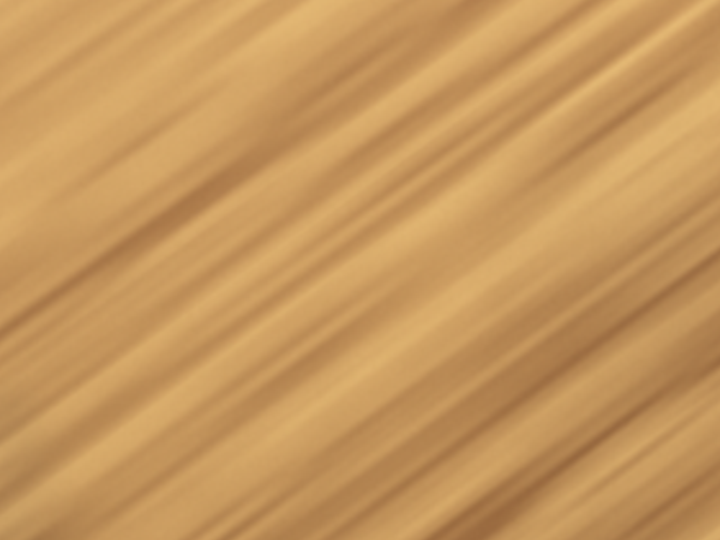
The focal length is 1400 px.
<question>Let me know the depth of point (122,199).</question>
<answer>164 mm</answer>
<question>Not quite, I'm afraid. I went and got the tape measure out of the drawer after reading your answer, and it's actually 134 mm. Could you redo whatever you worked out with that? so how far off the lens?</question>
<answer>134 mm</answer>
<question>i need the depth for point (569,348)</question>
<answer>147 mm</answer>
